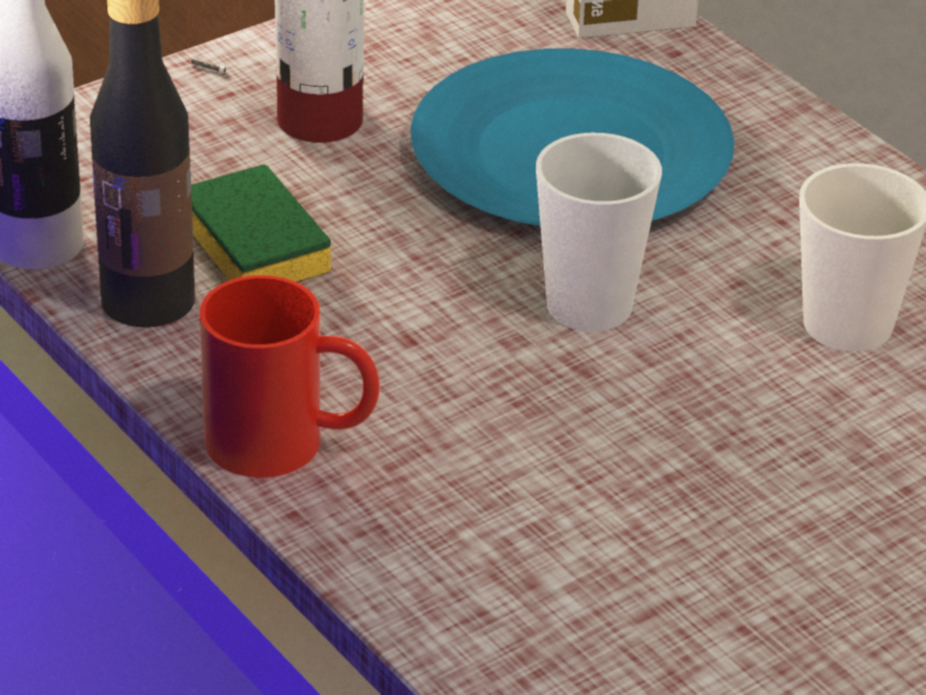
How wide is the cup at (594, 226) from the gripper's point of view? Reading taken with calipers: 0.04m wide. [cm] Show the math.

Real size ≈ 4.0 cm (from the question)
So the width is 4.0 cm.
